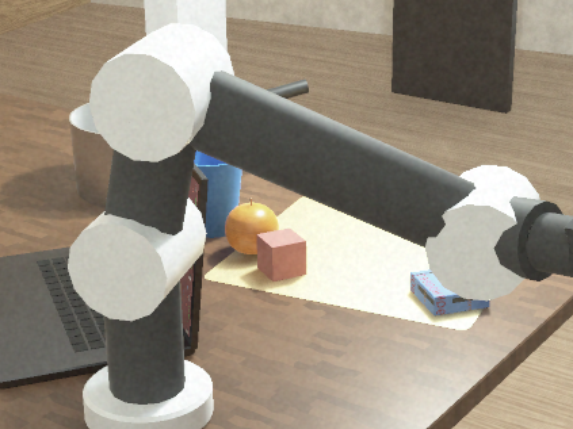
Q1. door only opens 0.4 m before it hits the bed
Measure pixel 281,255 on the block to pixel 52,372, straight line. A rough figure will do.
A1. 0.4 m

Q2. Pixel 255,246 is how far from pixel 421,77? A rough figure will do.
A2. 2.9 m

